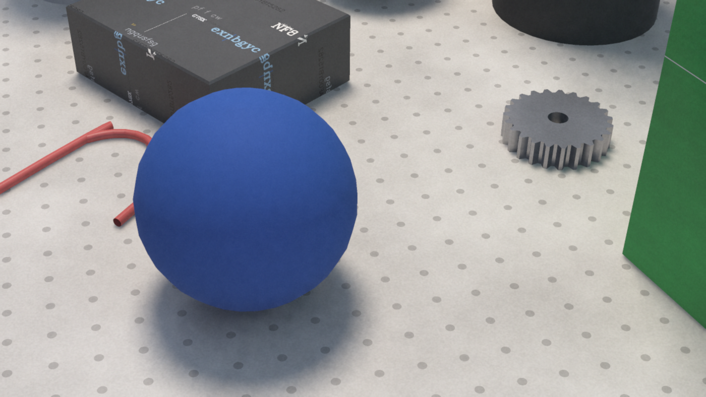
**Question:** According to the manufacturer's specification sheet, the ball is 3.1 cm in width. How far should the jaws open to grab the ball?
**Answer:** 3.1 cm.

